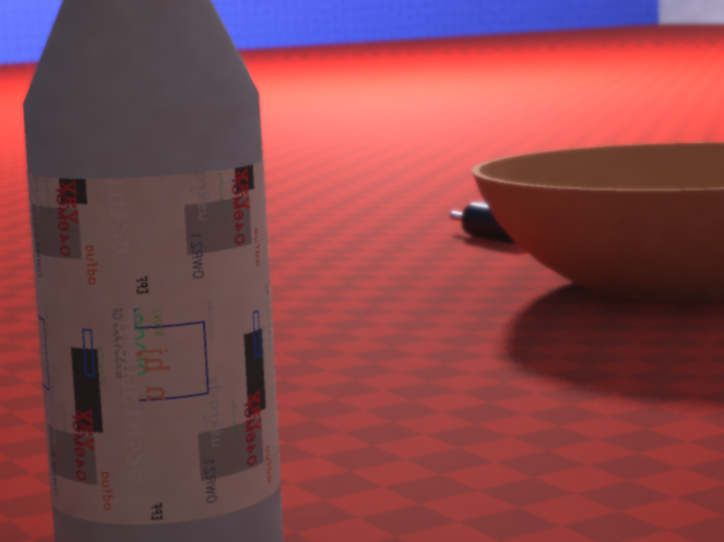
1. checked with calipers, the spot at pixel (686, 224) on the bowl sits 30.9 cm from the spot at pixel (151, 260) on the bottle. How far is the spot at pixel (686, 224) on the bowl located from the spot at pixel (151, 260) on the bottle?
30.9 cm.
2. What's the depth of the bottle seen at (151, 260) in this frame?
35.9 cm.
